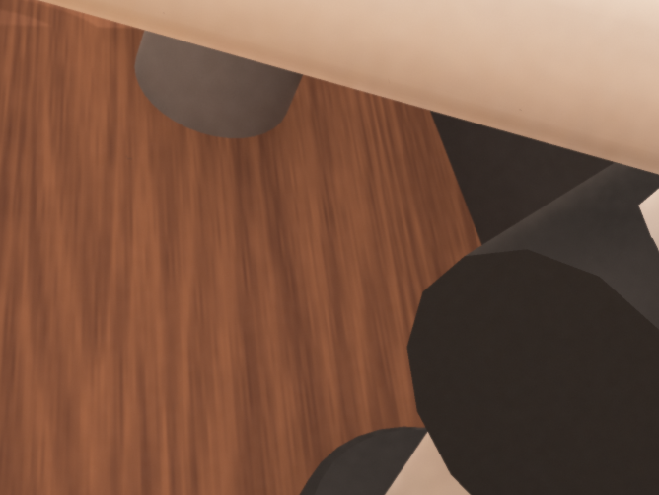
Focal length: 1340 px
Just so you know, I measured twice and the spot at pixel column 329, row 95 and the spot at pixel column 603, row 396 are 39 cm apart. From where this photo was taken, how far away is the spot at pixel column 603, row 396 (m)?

~0.361 m

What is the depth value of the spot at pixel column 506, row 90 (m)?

~0.332 m

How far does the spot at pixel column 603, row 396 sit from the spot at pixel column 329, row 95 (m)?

0.39 m

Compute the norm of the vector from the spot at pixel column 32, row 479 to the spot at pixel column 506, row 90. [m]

~0.265 m

